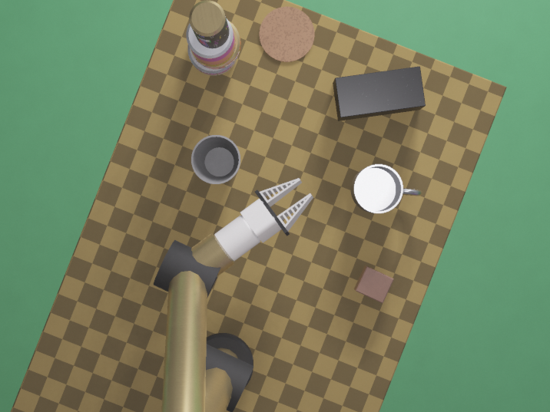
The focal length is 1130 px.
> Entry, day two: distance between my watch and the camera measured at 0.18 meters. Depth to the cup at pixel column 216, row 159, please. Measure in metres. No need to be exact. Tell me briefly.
Its depth is about 1.9 meters.
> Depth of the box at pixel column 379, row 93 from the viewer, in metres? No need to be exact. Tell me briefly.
I'd say 1.9 meters.
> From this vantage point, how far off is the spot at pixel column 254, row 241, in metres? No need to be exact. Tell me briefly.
About 1.8 meters from the camera.
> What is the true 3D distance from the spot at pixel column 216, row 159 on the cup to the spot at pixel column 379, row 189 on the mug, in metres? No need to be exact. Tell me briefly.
It's about 0.3 meters.
